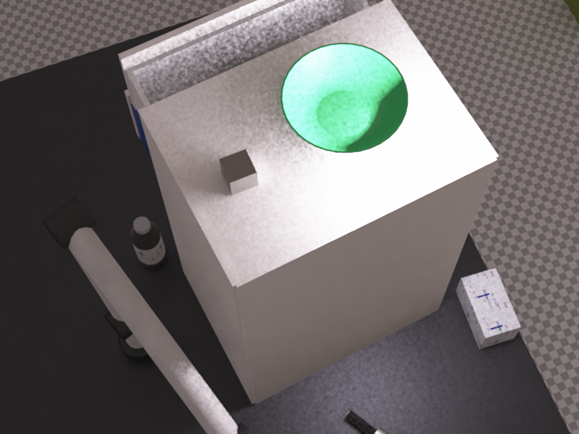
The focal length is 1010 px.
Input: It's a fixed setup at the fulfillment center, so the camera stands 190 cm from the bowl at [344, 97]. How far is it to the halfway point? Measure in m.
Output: That would be 0.95m.
